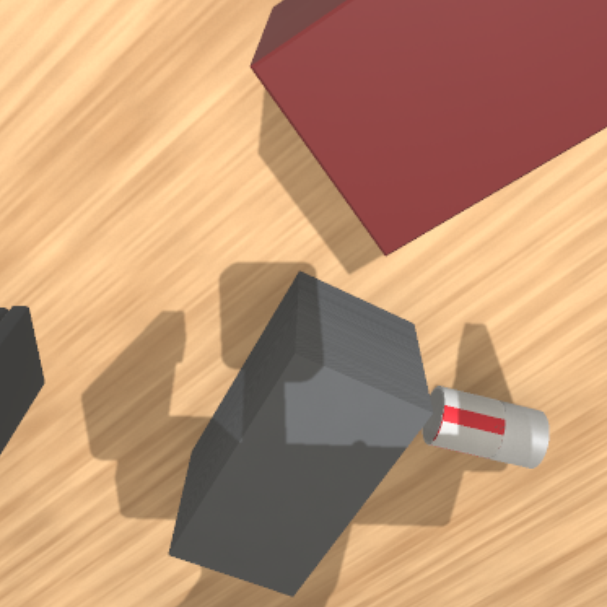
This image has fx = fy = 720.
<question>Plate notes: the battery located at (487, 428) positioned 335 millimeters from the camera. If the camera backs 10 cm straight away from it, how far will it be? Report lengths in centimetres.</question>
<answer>43.5</answer>
